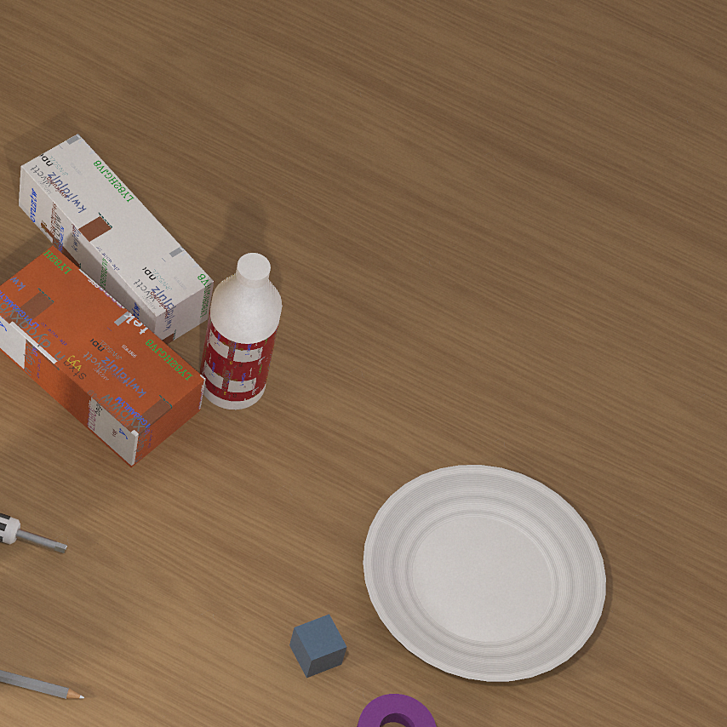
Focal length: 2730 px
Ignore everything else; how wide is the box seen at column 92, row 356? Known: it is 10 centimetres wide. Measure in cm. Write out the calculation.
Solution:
Real size = 10.0 cm (your figure)
No estimate is needed, so the answer is 10.0 cm.
